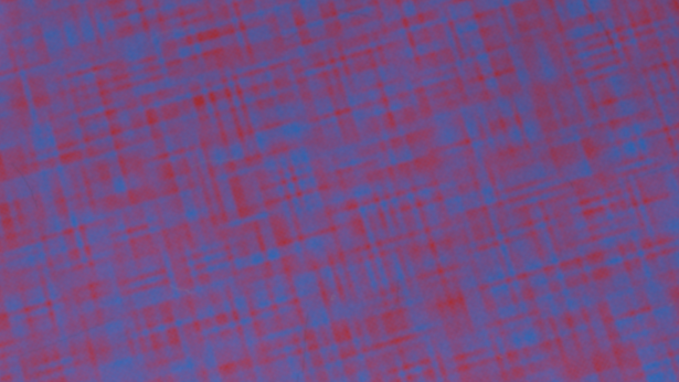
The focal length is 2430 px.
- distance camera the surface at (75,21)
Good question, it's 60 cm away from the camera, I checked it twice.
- 60 cm
